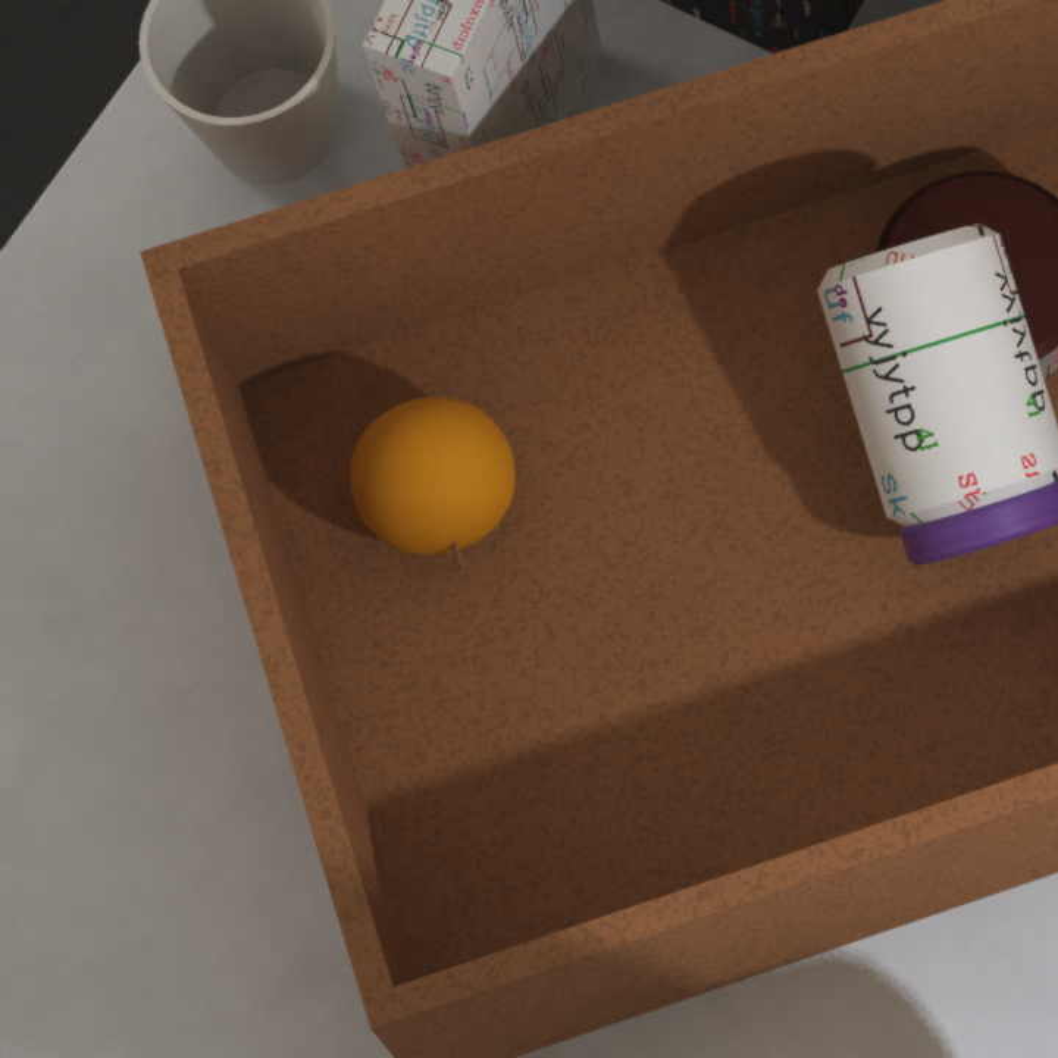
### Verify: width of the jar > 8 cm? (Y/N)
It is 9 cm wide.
Y

